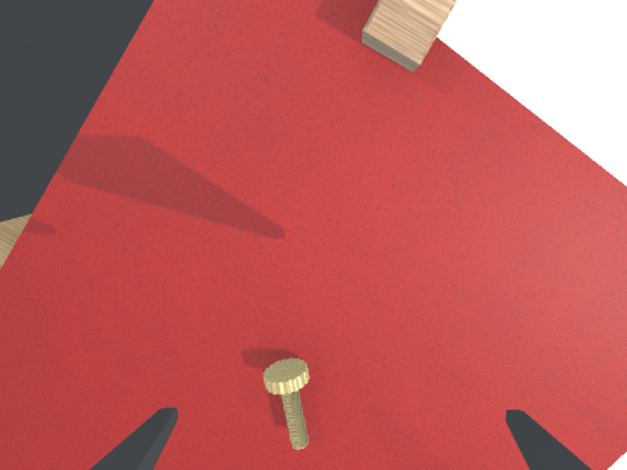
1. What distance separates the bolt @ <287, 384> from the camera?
22.3 centimetres
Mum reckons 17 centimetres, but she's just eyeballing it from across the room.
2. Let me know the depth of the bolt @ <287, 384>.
22.3 centimetres
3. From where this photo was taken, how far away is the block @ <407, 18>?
17.3 centimetres
